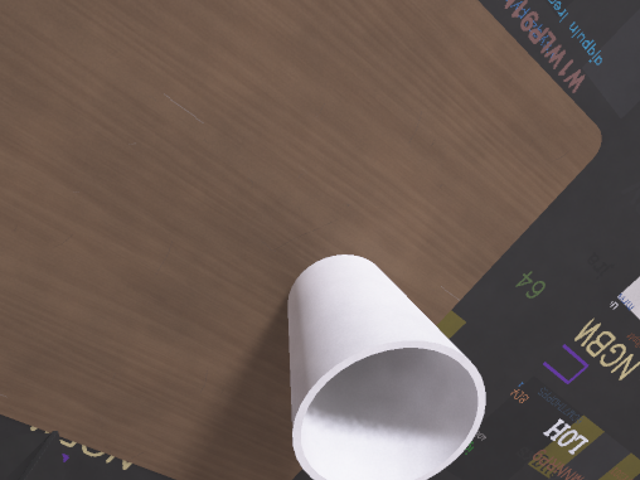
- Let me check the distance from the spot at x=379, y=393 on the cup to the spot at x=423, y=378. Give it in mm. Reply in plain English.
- ~23 mm
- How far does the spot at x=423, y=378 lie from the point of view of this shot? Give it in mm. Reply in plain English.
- It's roughly 244 mm from the lens.
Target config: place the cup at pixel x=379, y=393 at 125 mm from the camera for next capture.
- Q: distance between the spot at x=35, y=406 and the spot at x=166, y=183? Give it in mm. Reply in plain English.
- Roughly 129 mm in a straight line.
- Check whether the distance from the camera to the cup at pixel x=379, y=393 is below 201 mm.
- no
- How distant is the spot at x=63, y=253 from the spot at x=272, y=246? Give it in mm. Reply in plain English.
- Straight line: 88 mm.
